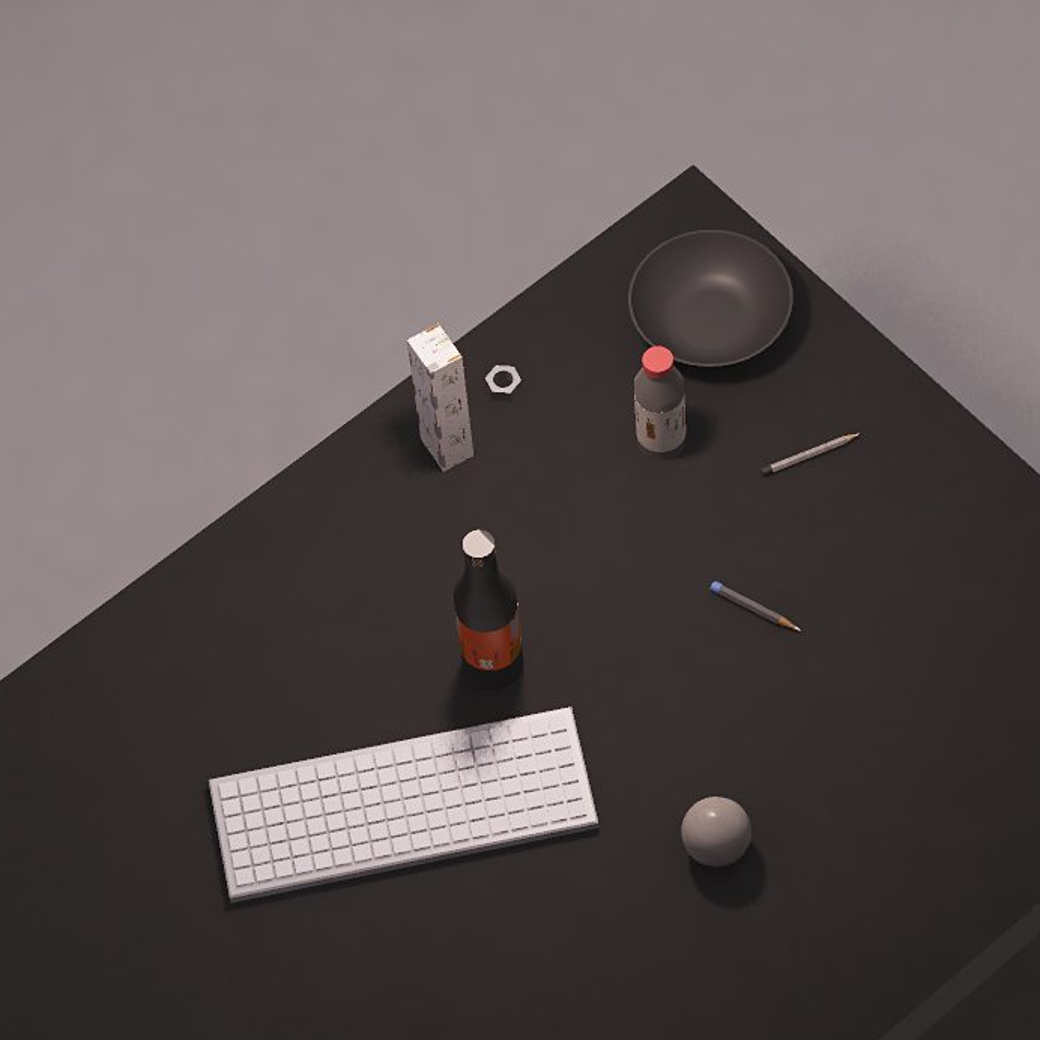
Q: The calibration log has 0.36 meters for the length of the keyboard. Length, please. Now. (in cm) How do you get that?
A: Physical span = 36.0 cm, as given
No estimate is needed, so the answer is 36.0 cm.
